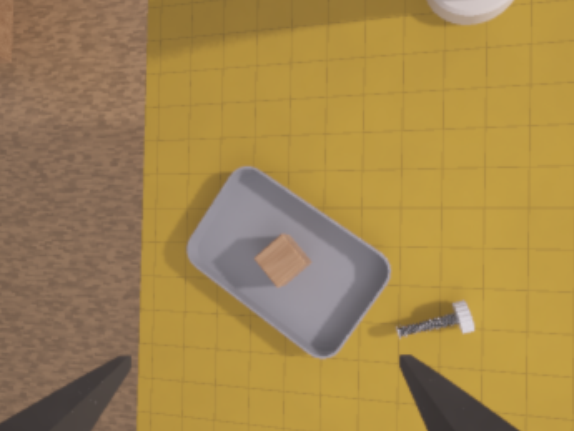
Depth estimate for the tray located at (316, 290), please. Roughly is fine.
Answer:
18 inches
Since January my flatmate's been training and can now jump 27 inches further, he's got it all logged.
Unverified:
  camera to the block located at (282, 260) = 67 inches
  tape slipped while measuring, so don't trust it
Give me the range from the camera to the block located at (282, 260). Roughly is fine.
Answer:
17 inches
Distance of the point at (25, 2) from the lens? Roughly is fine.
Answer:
62 inches
